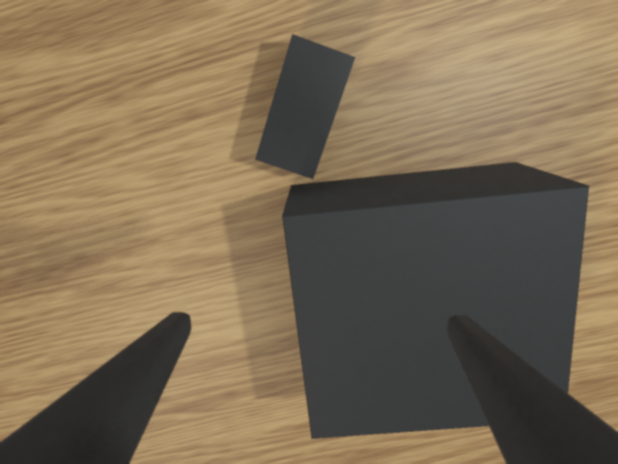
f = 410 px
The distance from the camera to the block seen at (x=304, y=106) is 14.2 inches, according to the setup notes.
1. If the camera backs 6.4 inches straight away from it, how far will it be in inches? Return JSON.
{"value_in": 20.6}
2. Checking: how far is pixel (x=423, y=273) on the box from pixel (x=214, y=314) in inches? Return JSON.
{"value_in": 10.5}
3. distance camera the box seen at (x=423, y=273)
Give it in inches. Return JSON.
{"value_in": 13.3}
